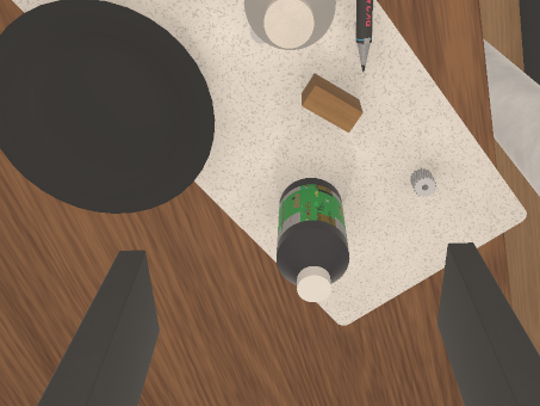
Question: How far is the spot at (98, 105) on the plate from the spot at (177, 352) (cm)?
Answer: 34.1

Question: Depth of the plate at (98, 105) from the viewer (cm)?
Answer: 55.7

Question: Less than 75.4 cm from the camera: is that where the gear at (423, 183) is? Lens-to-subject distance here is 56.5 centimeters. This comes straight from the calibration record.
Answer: yes

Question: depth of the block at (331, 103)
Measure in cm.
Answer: 50.9

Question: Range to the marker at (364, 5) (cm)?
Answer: 48.3

